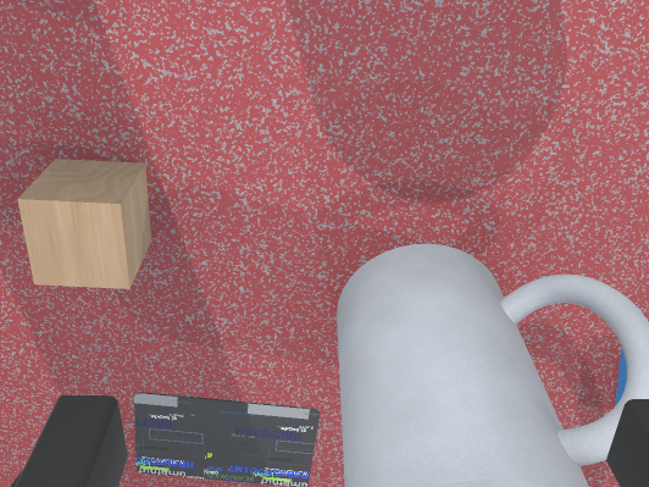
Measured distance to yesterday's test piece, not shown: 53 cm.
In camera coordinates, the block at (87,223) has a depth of 20.4 cm.
